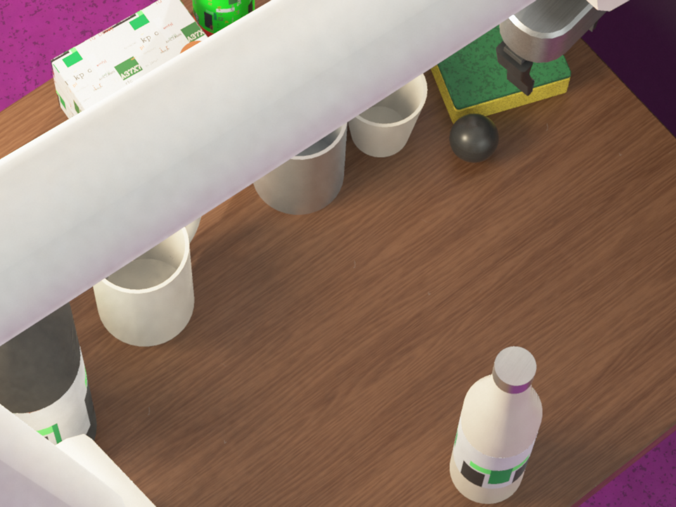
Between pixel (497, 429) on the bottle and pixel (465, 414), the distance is 1.3 inches.
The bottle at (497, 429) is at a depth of 61.8 inches.
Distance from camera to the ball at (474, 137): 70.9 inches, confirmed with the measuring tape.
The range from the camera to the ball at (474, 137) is 70.9 inches.
